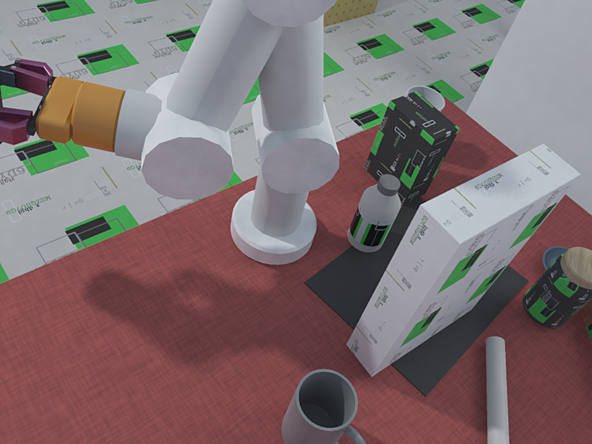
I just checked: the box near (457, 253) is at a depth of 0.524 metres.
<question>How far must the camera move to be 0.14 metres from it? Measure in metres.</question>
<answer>0.384 metres</answer>
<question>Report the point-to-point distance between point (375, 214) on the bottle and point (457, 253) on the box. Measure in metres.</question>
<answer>0.27 metres</answer>
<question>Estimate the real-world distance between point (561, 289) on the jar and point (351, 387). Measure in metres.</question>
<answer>0.351 metres</answer>
